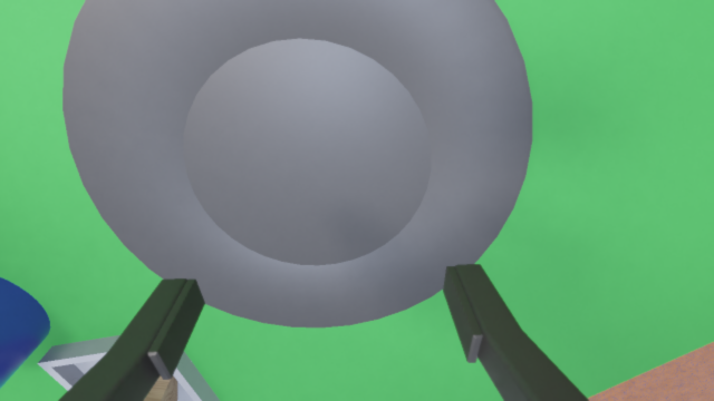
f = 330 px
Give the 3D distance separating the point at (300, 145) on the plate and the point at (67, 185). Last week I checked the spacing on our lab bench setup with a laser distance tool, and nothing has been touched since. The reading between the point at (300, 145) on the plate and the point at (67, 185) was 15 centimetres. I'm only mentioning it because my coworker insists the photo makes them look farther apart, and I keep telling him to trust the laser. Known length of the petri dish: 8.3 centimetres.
I'll go with the given 15 centimetres.
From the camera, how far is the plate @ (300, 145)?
19.6 centimetres from the camera.
